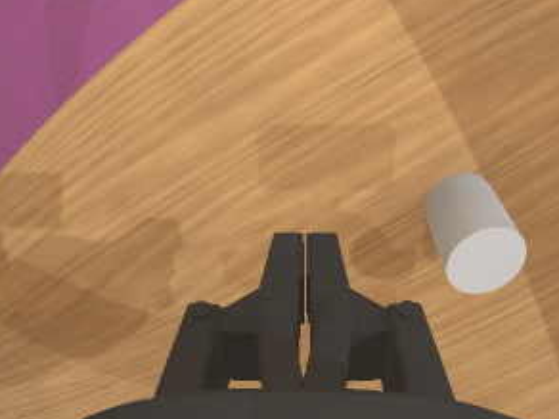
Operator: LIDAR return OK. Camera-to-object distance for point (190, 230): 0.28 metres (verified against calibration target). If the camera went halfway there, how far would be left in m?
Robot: 0.14 metres.
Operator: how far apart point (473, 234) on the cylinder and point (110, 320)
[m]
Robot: 0.28 metres.
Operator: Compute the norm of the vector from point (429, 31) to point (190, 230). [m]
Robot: 0.19 metres.
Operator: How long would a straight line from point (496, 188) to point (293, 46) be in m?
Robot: 0.15 metres.
